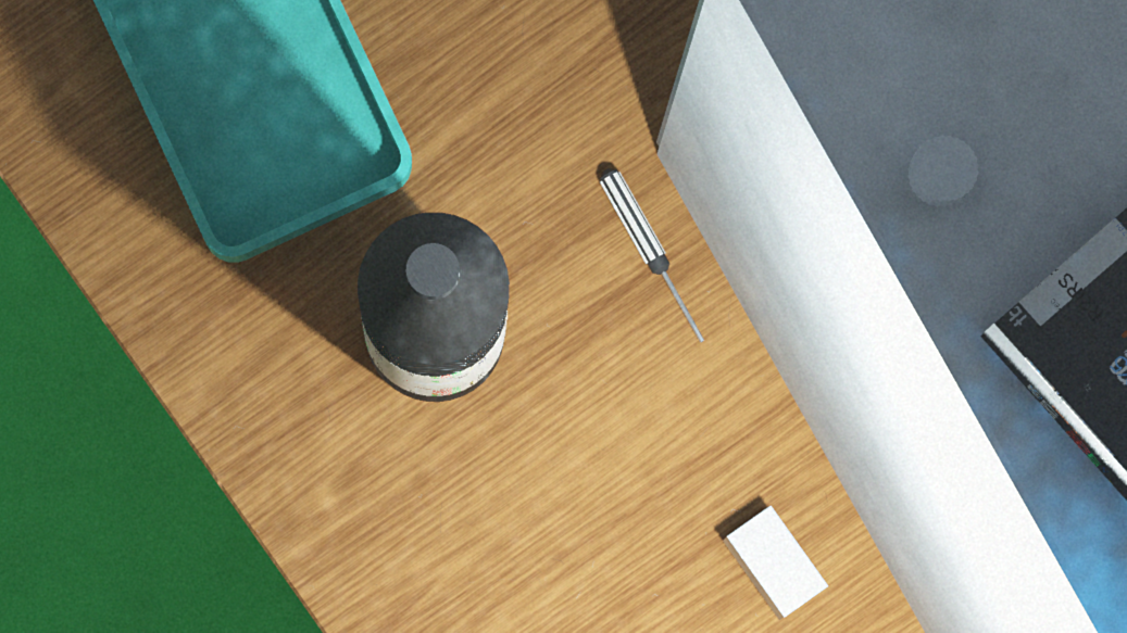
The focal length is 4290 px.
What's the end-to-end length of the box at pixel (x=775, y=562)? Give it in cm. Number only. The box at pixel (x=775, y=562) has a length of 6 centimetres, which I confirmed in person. 6
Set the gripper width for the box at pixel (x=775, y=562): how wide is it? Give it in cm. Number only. 4
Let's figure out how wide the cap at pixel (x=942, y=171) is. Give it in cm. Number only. 3
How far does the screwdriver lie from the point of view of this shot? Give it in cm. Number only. 270
